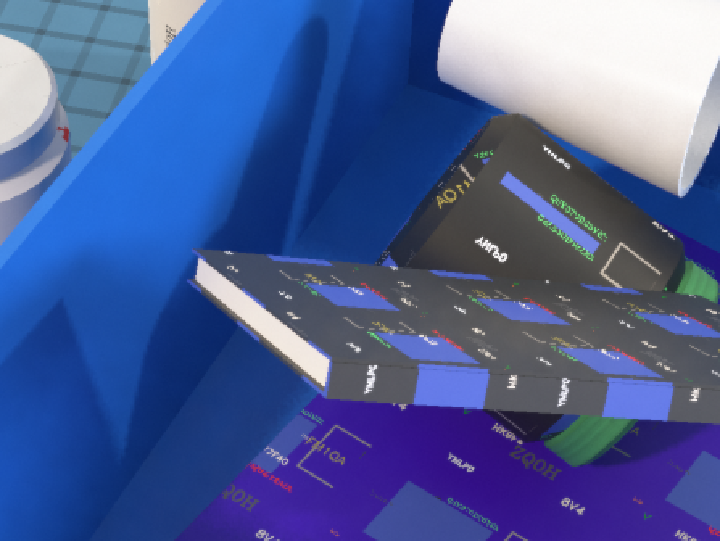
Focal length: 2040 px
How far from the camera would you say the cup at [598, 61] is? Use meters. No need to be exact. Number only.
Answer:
0.67
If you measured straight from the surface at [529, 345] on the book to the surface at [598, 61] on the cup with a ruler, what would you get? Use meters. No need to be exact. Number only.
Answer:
0.16
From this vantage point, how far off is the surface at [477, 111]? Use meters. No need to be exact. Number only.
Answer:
0.86
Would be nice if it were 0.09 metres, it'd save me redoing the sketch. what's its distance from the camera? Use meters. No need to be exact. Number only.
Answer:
0.86
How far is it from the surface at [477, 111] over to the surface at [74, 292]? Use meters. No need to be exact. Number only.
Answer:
0.29
